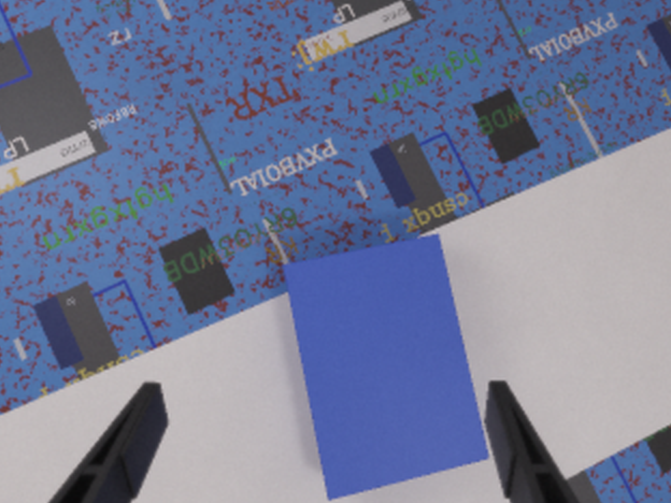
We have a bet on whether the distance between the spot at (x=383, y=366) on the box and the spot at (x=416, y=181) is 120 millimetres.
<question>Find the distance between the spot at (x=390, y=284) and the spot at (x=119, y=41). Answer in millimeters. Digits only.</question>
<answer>271</answer>
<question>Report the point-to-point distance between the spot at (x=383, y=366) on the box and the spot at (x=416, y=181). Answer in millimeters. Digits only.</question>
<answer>143</answer>
